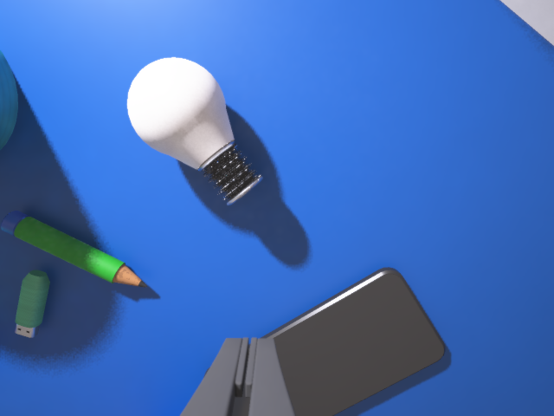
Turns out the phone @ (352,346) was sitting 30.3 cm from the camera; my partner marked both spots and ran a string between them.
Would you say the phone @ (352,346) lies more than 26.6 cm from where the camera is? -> Yep.
